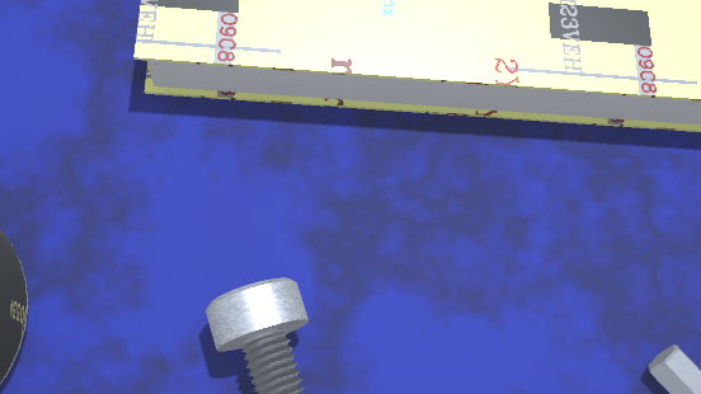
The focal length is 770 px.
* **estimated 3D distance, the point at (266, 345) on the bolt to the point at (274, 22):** 7 cm
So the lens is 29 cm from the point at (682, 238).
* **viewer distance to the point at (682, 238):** 29 cm
